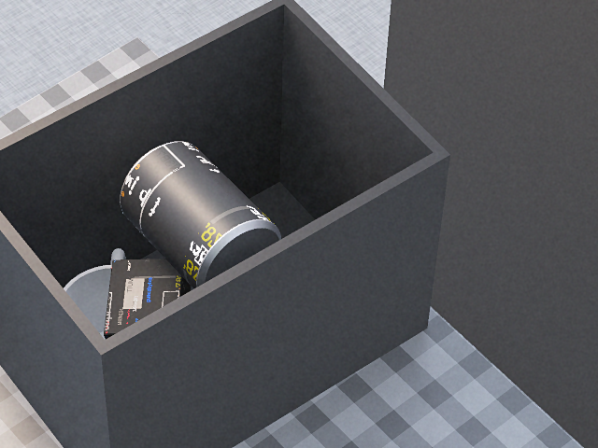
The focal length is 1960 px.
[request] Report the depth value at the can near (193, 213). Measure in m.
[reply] 1.39 m
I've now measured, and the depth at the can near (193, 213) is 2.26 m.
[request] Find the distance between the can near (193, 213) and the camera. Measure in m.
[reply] 2.26 m
